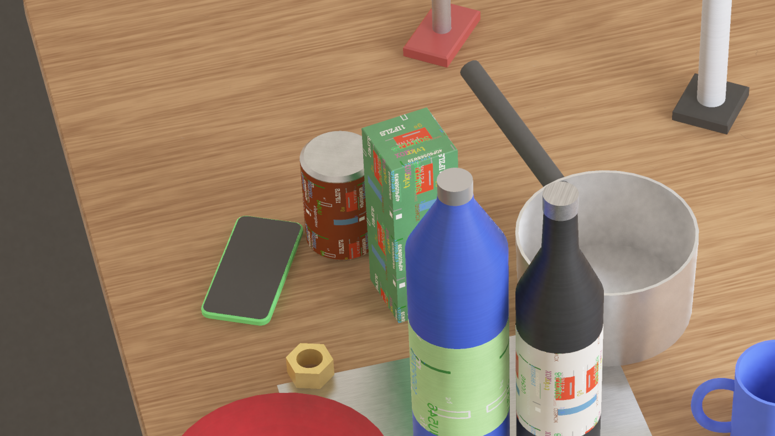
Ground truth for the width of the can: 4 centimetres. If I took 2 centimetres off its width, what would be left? 2 centimetres
